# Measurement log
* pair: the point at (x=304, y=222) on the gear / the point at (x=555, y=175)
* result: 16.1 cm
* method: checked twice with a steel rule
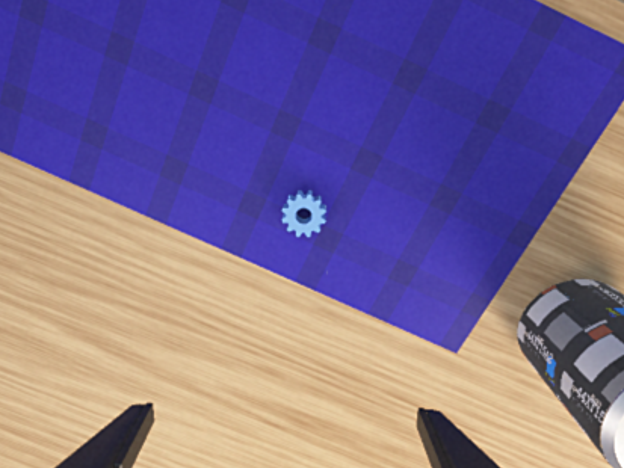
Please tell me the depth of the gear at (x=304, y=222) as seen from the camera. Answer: 30.1 cm
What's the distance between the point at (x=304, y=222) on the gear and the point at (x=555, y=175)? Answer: 16.1 cm
